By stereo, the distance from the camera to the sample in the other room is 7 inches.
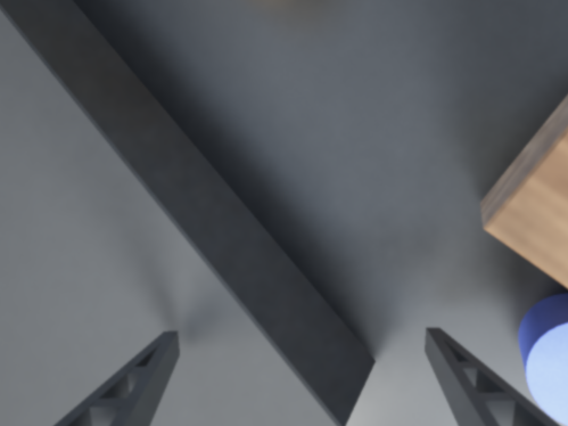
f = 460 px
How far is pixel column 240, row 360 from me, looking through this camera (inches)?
5.2 inches

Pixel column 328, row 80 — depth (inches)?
6.2 inches

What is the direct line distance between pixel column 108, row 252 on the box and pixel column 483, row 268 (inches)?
4.7 inches

